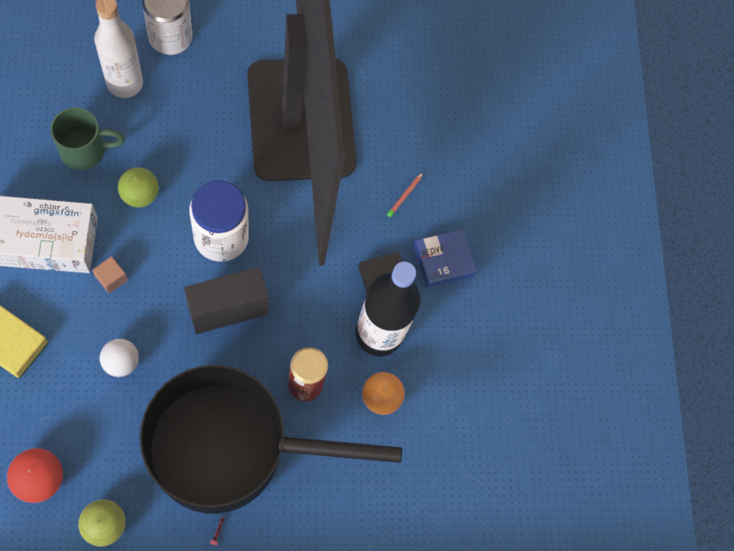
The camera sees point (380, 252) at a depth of 1.71m.
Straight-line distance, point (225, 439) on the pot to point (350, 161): 0.5m.
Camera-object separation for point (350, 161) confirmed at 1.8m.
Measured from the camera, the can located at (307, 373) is 1.55m away.
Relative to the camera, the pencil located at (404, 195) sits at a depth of 1.79m.
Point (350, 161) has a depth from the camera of 1.8m.
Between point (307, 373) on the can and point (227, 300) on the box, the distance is 0.17m.
